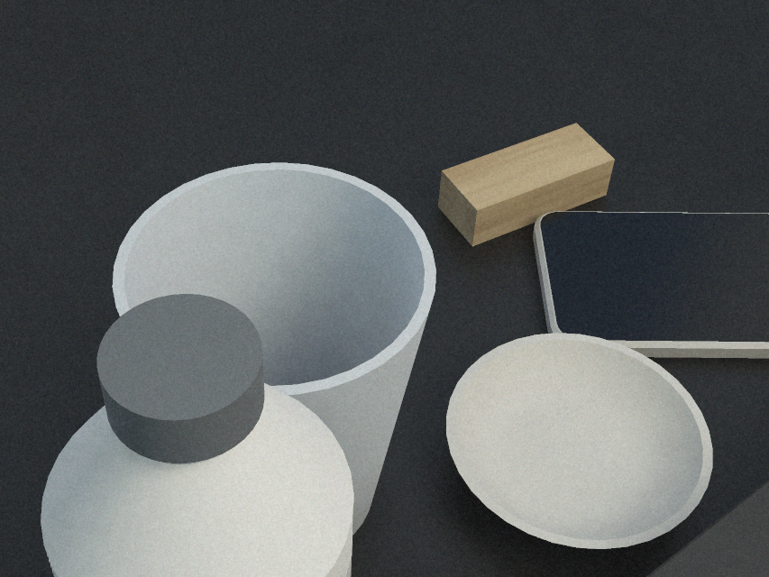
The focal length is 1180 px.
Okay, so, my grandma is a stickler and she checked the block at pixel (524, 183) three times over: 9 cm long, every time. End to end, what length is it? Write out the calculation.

True size = 9.0 cm (from the question)
So the length is 9.0 cm.
